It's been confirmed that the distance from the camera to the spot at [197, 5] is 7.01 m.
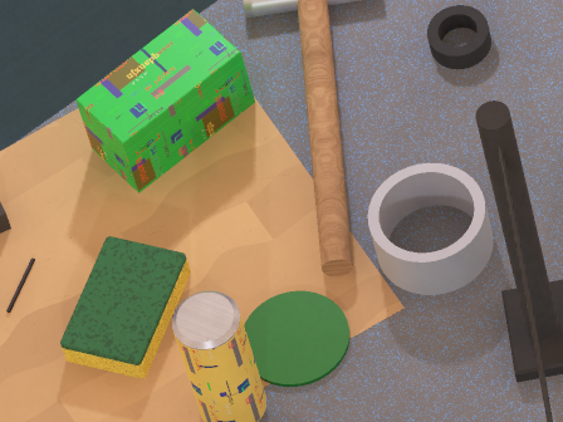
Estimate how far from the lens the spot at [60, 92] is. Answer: Approximately 6.96 m
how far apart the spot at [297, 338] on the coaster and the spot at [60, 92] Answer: Approximately 1.03 m
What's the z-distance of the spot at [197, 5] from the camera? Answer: 7.01 m
